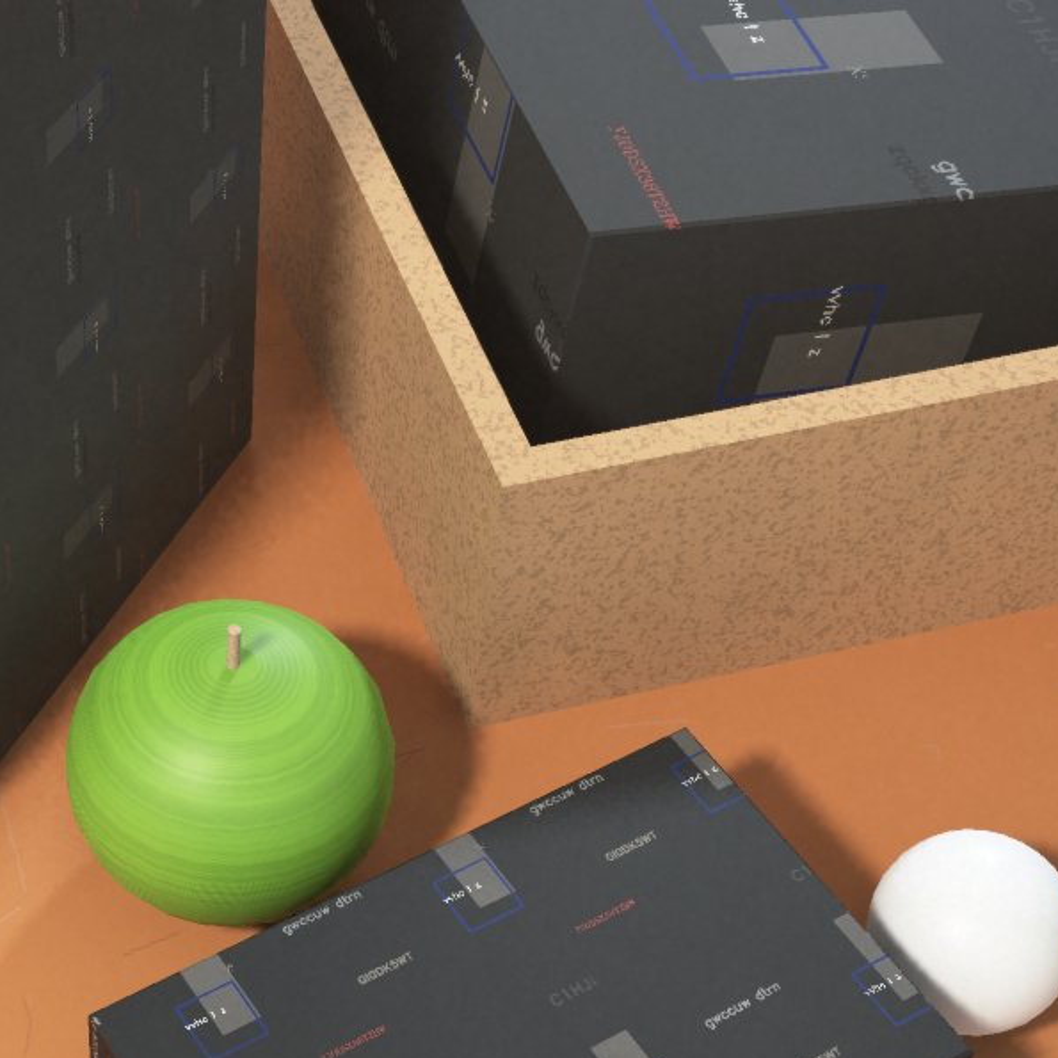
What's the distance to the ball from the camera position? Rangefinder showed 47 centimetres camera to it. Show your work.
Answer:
Distance = 47.0 cm (as stated)
Answer: 47.0 cm
